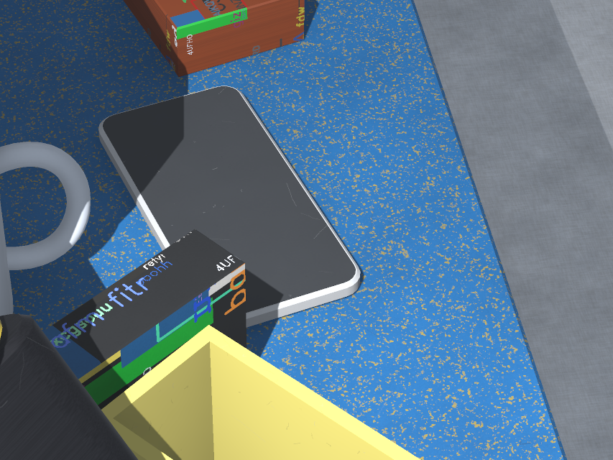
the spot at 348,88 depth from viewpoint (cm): 96.2
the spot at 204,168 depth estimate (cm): 90.6
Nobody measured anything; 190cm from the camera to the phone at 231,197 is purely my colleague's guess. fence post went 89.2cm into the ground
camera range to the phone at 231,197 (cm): 89.2
